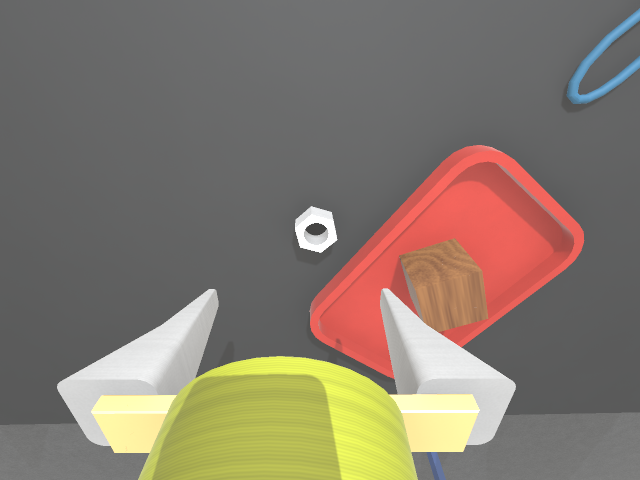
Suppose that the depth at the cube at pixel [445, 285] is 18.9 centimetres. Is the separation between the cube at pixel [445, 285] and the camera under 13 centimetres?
No.
